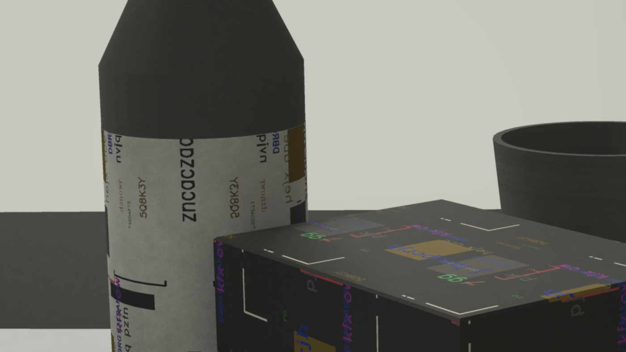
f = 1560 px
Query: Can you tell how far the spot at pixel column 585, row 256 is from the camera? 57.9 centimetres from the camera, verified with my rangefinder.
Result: Based on your figure, 57.9 centimetres.
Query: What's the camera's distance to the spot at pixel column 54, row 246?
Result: Depth: 624.2 centimetres.
